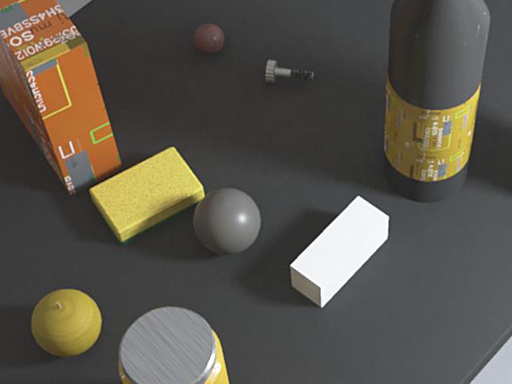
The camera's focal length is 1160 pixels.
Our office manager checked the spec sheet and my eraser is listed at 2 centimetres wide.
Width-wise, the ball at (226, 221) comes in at 6.4 centimetres.
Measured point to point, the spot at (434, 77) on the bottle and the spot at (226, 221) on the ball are 24.6 centimetres apart.
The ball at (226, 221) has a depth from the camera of 110.9 centimetres.
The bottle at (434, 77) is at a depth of 102.5 centimetres.
